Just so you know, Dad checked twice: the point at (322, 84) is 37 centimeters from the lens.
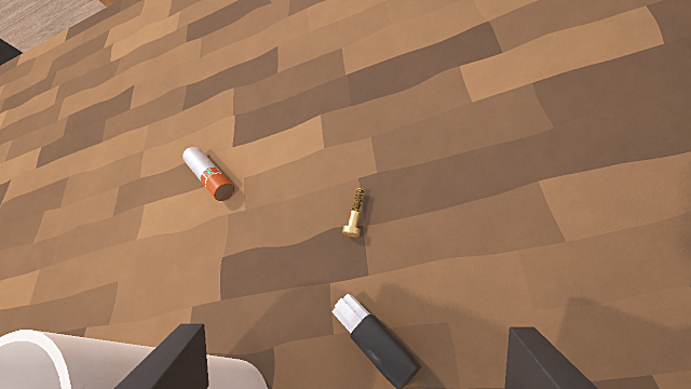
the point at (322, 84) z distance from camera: 37 centimeters.
